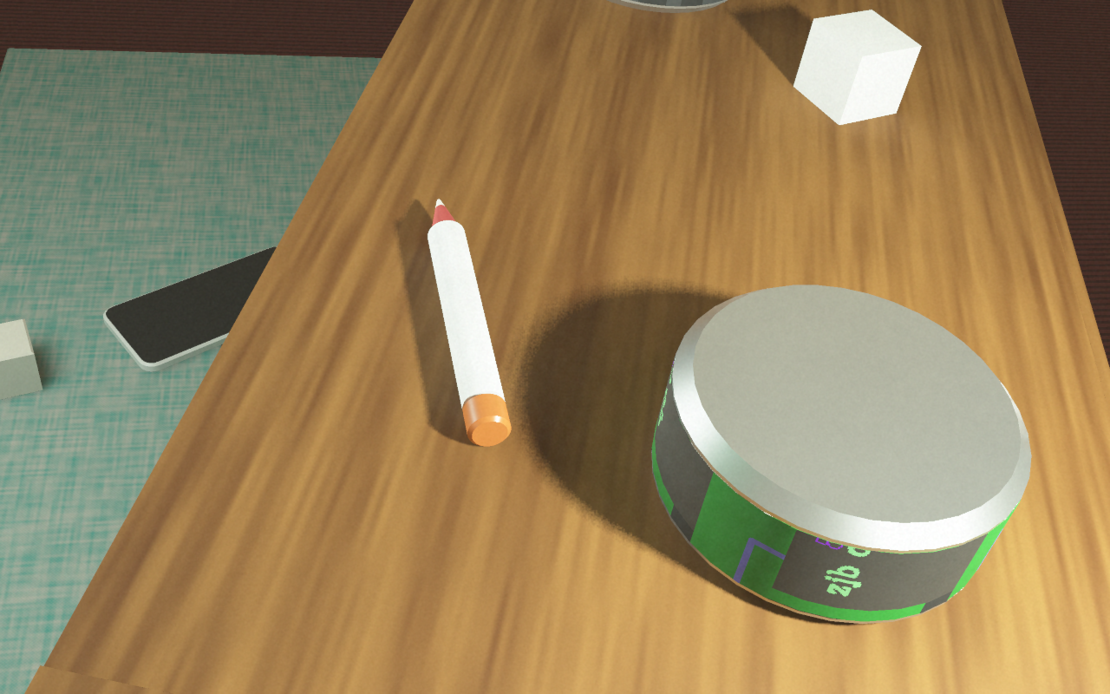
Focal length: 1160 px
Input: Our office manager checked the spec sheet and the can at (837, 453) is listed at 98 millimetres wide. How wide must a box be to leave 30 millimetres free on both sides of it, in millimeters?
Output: 158
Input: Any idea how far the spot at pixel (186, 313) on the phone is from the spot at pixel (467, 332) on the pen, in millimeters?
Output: 760
